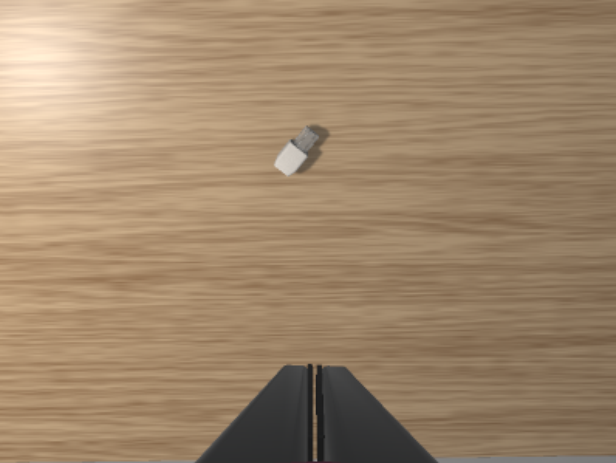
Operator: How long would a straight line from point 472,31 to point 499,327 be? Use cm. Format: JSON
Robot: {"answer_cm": 23.6}
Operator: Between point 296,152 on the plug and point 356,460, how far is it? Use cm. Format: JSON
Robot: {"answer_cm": 33.6}
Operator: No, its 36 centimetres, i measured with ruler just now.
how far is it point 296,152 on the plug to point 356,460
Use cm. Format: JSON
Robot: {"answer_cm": 36}
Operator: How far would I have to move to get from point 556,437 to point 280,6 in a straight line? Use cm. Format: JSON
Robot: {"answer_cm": 46.4}
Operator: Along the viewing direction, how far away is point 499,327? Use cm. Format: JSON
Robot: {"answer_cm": 51.8}
